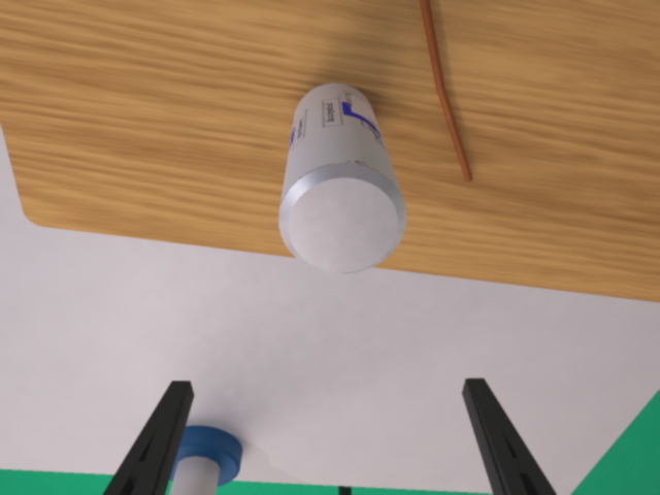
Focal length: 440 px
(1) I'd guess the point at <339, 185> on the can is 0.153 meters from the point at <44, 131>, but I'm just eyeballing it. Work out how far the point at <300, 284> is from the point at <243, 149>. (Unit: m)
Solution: approximately 0.125 meters
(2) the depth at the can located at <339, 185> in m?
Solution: approximately 0.168 meters
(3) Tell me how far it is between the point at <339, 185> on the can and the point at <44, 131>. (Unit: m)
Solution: approximately 0.233 meters
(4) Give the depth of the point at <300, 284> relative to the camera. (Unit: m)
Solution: approximately 0.368 meters
